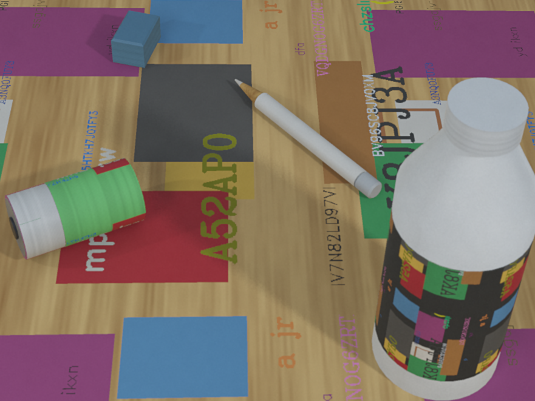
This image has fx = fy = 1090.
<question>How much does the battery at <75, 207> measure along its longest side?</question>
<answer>Roughly 0.064 m</answer>
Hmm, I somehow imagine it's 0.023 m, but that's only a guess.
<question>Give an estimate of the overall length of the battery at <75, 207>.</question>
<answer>Roughly 0.064 m</answer>
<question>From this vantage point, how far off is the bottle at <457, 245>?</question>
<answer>Roughly 0.418 m</answer>
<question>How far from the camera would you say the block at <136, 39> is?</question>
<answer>Roughly 0.635 m</answer>
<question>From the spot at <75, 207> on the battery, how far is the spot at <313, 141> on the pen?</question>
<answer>Roughly 0.137 m</answer>
